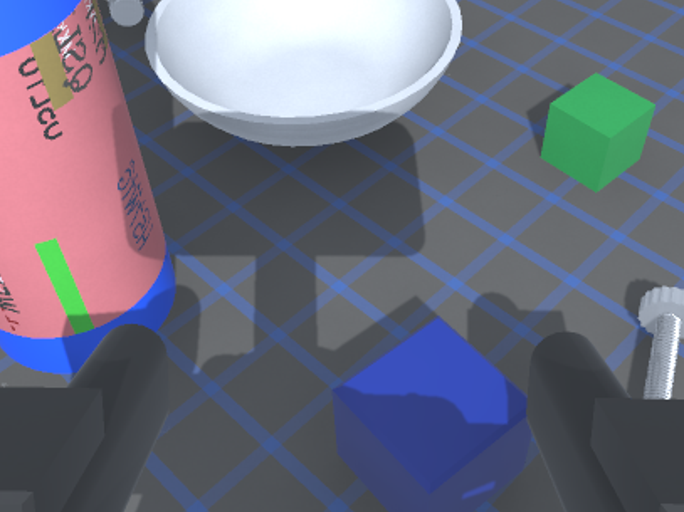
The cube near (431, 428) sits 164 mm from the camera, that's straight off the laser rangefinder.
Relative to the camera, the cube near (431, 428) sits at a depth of 164 mm.
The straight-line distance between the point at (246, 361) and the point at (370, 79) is 112 mm.
